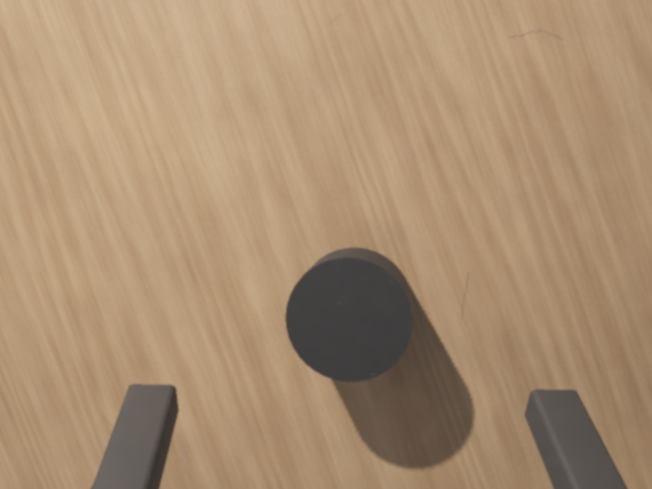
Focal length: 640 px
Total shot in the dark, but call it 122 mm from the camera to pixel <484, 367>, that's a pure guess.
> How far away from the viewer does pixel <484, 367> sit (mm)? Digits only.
209
